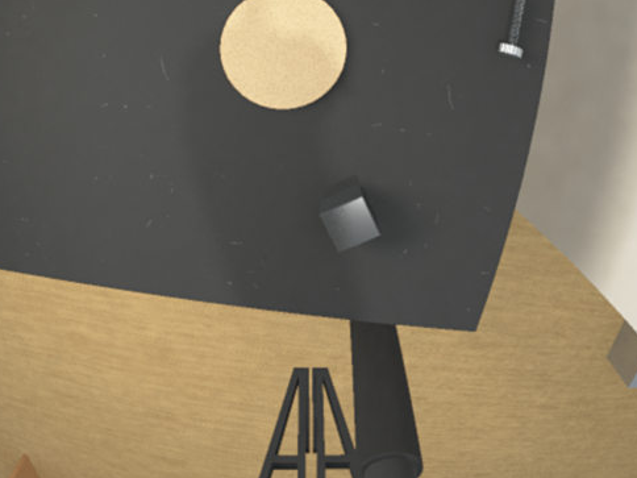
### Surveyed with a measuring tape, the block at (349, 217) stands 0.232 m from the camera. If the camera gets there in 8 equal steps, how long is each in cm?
That would be 2.9 cm.

